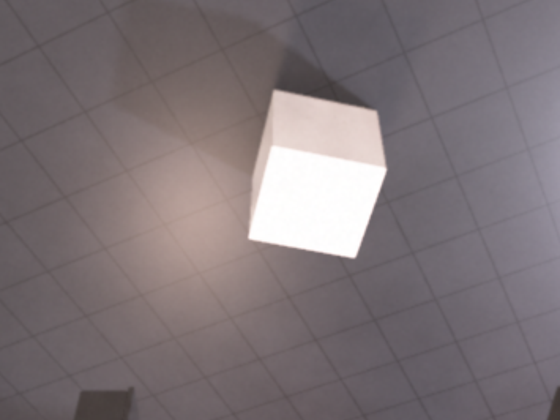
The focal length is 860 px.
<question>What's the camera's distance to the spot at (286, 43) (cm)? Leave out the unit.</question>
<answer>43.3</answer>
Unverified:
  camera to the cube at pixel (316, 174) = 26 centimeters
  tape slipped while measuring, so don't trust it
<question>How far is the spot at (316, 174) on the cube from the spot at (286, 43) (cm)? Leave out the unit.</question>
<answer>7</answer>
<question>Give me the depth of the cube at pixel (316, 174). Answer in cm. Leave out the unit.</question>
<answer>41.2</answer>
